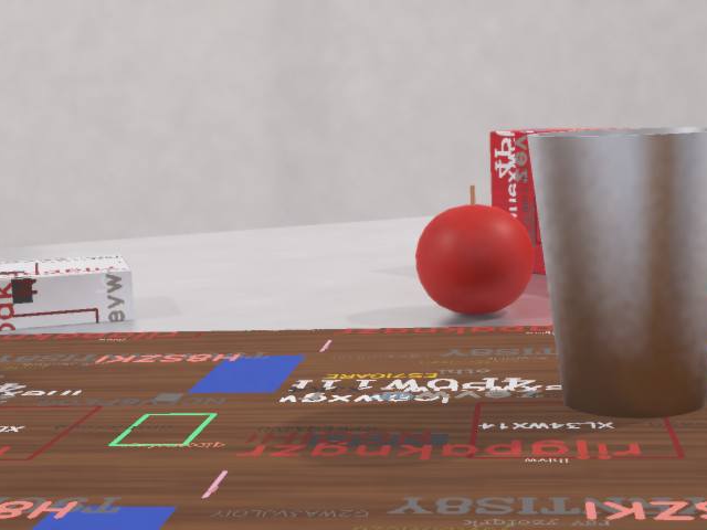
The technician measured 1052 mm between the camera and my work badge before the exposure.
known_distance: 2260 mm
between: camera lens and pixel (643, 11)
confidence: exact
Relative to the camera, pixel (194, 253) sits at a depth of 691 mm.
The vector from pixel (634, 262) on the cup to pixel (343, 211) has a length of 1851 mm.
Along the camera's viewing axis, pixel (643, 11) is 2260 mm out.
